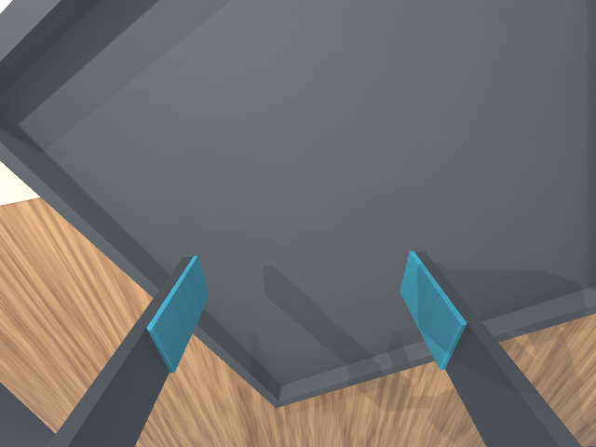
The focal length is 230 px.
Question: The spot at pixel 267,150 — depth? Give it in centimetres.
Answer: About 10.4 cm

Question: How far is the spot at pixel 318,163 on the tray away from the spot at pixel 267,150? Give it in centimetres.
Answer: About 2.3 cm

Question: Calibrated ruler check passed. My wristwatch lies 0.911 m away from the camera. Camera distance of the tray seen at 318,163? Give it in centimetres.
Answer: About 10.6 cm

